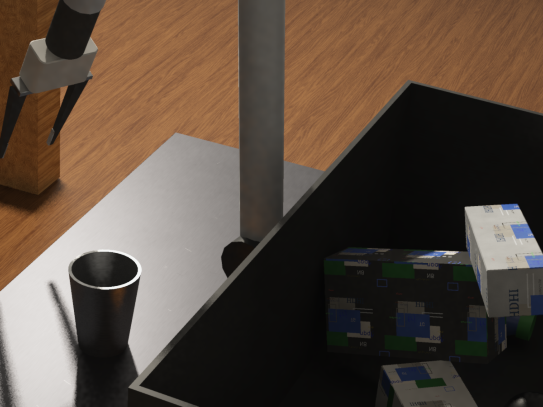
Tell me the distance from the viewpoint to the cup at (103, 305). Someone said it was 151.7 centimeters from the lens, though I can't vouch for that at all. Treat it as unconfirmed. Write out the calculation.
Physical span ≈ 5.9 cm
Opposite edges: (73, 303), (135, 303)
Span in the image = 135 − 73 = 62 px
Focal length ≈ 1310 px
Depth = focal length × physical span ÷ span in the image = 1310 × 5.9 ÷ 62 = 124.7 cm
